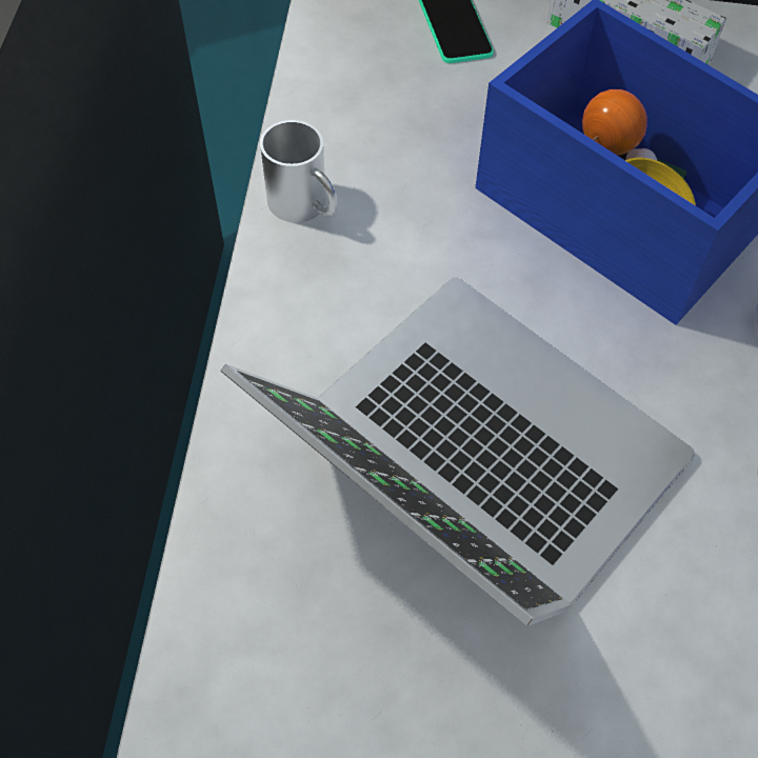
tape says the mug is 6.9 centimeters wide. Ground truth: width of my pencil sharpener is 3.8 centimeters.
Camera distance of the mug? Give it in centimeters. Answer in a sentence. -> Relative to the camera, the mug sits at a depth of 119.3 centimeters.
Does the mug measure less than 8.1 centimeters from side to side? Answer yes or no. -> yes
